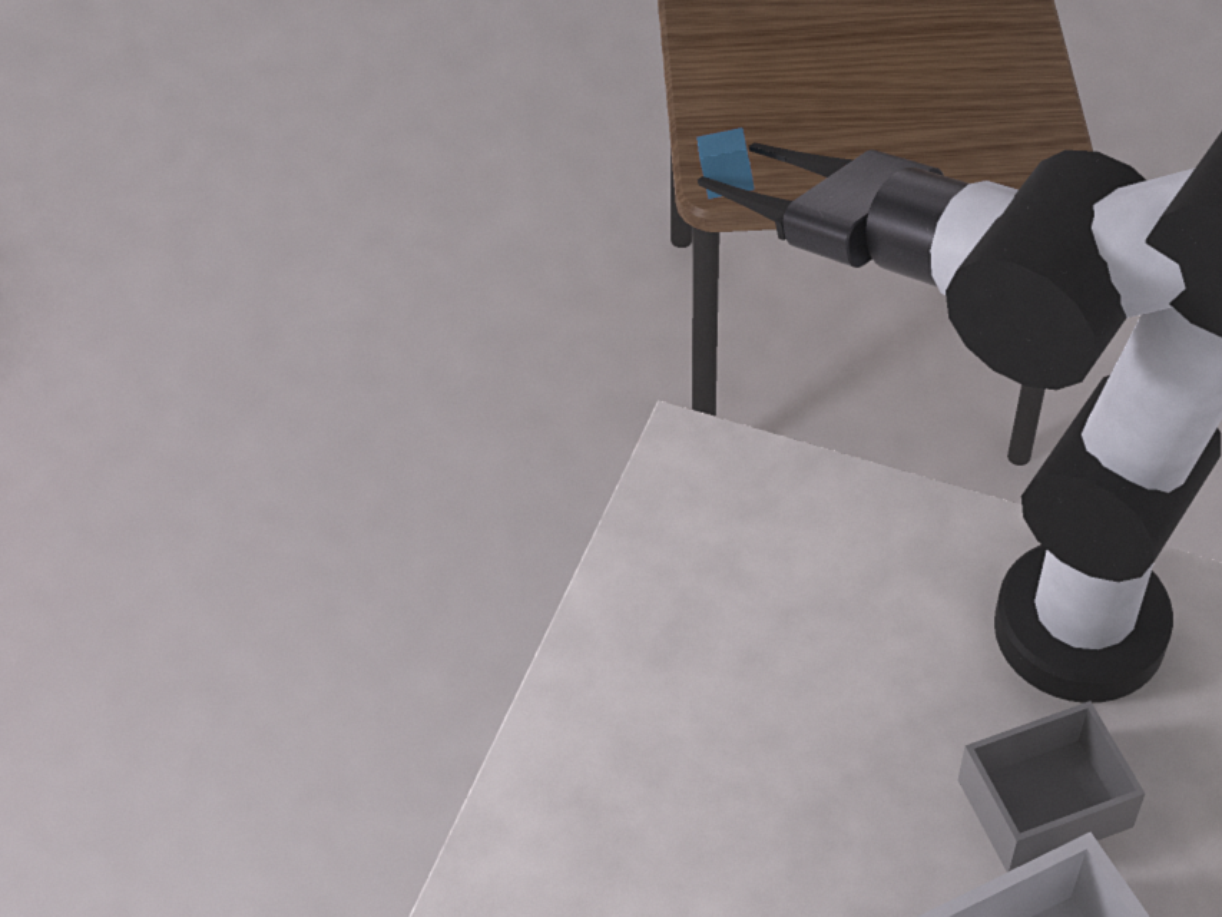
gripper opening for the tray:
0.11 meters
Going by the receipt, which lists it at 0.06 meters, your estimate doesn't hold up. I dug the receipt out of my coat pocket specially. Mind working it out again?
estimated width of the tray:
0.06 meters
